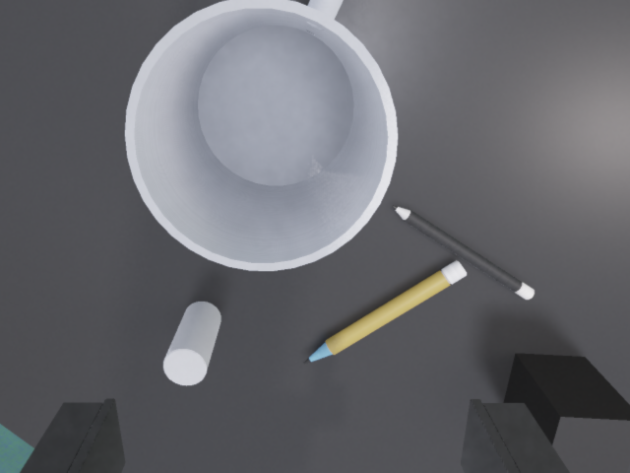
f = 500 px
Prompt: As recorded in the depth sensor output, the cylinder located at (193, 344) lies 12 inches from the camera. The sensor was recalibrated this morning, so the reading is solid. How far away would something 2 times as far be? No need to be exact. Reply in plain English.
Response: It works out to 24 inches.

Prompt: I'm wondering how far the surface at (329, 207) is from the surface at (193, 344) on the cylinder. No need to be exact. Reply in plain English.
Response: Measured point to point, the surface at (193, 344) on the cylinder and the surface at (329, 207) are 5 inches apart.

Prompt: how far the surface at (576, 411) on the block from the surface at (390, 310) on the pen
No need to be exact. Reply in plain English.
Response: A straight line from the surface at (576, 411) on the block to the surface at (390, 310) on the pen would be 5 inches long.

